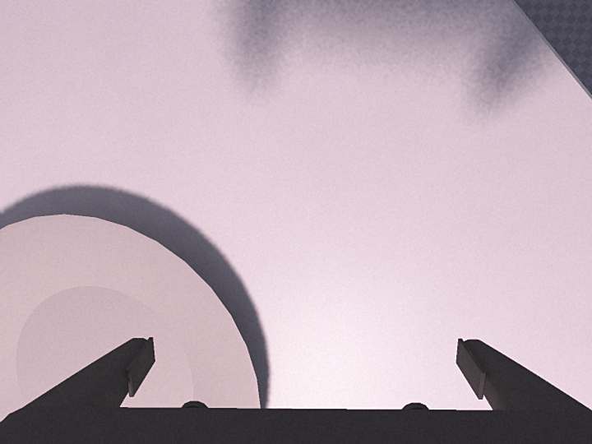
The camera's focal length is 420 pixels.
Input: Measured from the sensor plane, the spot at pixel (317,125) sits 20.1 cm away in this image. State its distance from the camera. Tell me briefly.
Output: No need to estimate: it's 20.1 cm.
